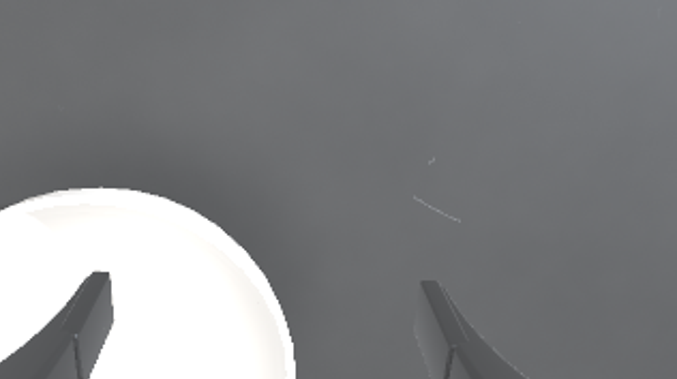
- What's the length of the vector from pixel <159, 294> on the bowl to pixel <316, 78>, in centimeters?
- roughly 11.7 centimetres
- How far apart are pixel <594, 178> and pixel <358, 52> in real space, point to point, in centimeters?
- roughly 11.7 centimetres
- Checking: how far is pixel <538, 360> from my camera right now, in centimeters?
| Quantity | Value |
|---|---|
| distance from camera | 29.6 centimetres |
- 29.6 centimetres
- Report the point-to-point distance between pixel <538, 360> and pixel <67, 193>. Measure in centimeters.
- roughly 23.1 centimetres
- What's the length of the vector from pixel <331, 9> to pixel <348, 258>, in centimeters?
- roughly 10.7 centimetres
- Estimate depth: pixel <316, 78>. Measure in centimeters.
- roughly 23.5 centimetres
